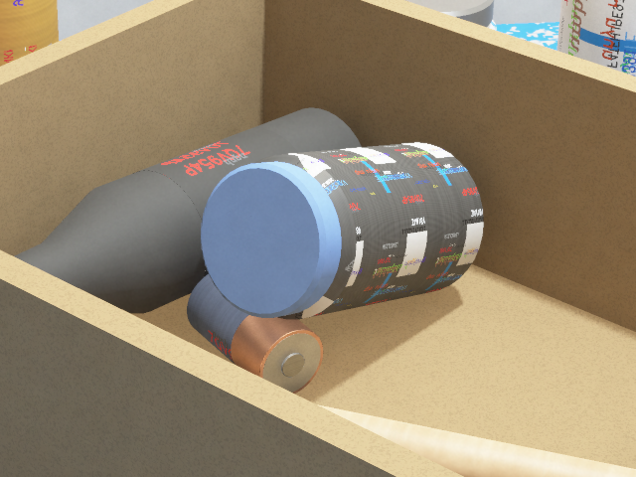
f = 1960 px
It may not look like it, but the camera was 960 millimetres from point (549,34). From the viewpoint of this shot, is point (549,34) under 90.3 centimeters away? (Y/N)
N
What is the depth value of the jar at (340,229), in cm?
64.8
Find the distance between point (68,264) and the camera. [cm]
66.3
